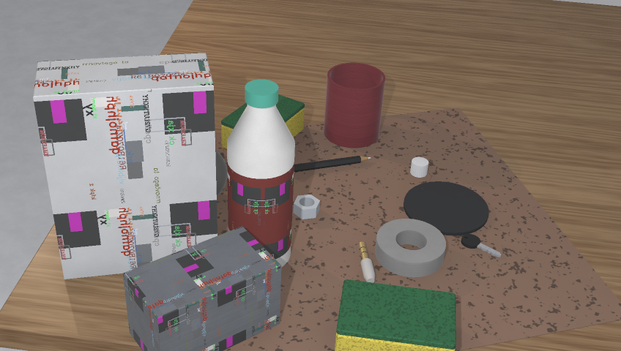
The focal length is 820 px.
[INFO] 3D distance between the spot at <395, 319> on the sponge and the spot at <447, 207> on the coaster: 0.228 m.
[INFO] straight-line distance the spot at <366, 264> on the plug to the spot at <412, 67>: 0.461 m.
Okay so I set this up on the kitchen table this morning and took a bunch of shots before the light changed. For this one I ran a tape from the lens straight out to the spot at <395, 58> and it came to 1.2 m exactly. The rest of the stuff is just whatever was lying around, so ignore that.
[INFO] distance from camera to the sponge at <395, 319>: 0.708 m.
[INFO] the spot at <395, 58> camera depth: 1.2 m.
